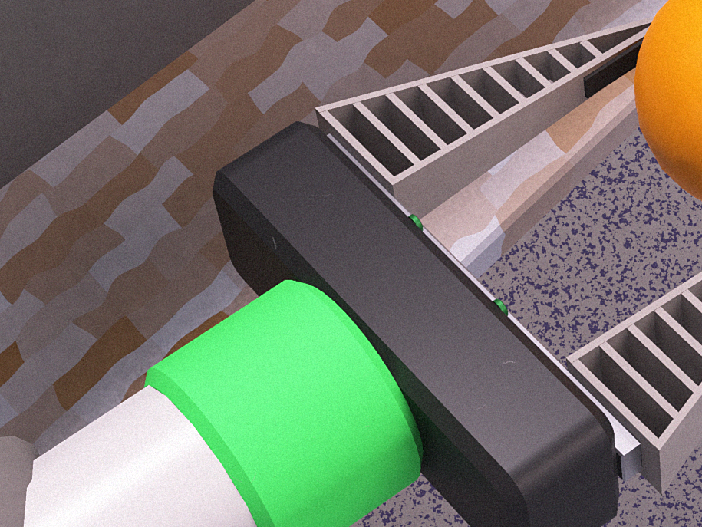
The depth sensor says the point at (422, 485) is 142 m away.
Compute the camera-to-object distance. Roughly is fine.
It looks closer to 142 centimeters, so I'd double-check that 142 m.
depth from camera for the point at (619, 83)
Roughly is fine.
That's 77 centimeters.
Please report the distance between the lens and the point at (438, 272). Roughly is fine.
Depth: 61 centimeters.
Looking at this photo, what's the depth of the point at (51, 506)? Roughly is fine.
58 centimeters from the camera.
